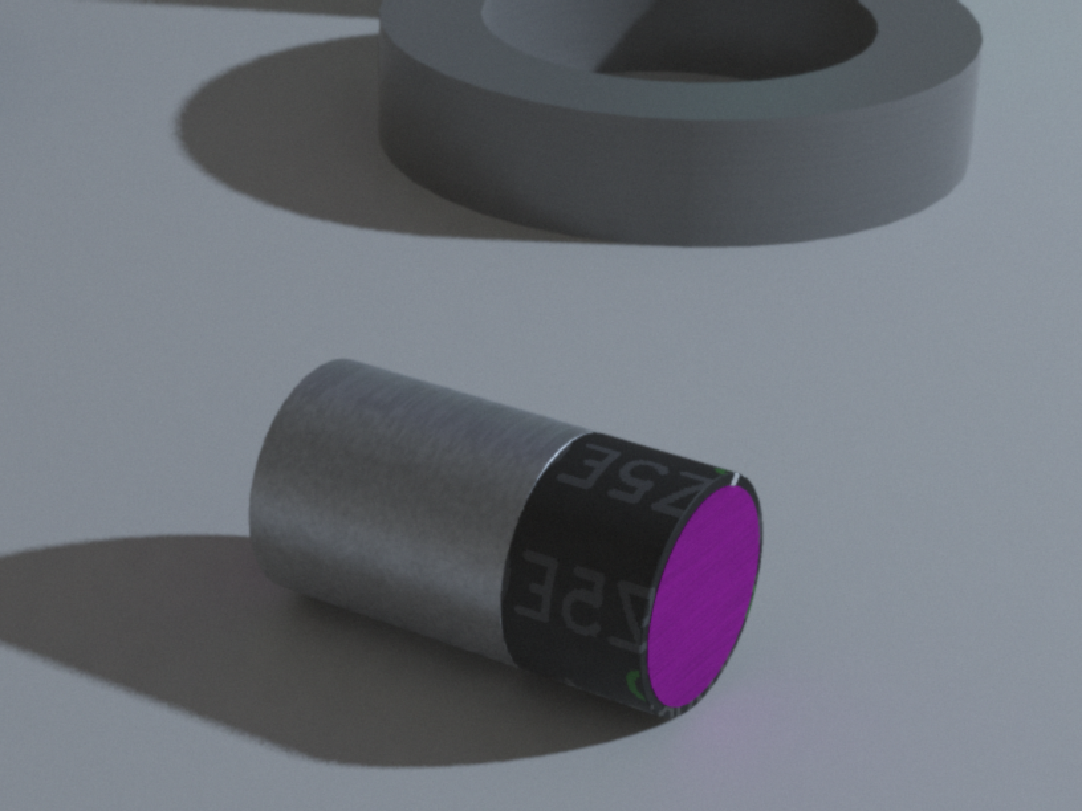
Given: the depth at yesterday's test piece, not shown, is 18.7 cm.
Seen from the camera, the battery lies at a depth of 38 cm.
